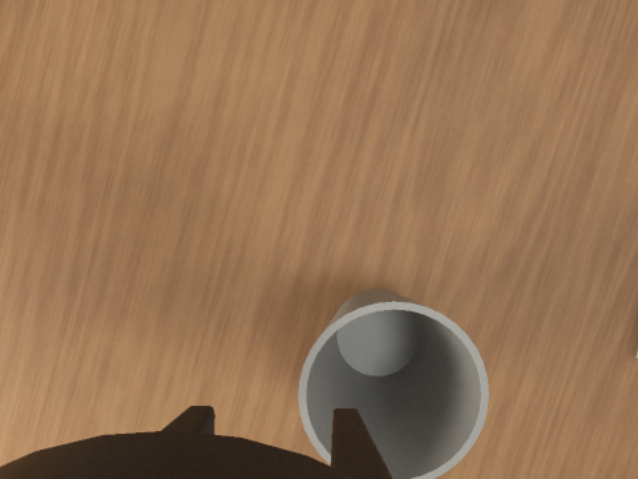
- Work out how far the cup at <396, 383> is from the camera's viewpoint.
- Roughly 28.1 centimetres
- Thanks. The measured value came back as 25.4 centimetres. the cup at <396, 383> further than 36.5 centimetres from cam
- No
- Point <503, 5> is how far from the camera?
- Roughly 25.4 centimetres
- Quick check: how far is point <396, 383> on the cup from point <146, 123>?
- Roughly 17.4 centimetres
